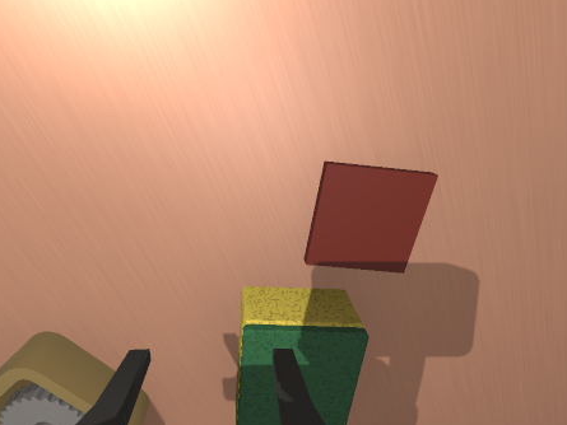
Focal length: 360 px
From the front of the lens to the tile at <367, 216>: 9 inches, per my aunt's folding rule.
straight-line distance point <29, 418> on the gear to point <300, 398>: 10 inches.
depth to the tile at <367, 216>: 9 inches.
